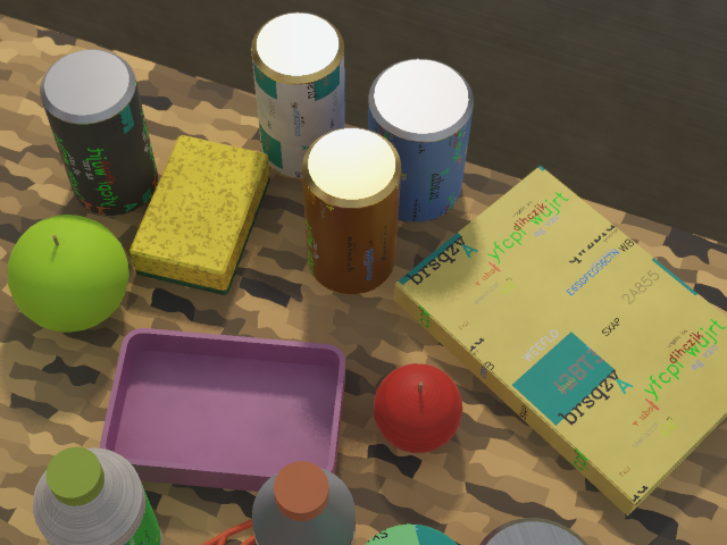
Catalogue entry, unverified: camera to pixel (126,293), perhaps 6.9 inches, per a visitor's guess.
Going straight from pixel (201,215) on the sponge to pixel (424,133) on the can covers 7 inches.
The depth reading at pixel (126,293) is 34.5 inches.
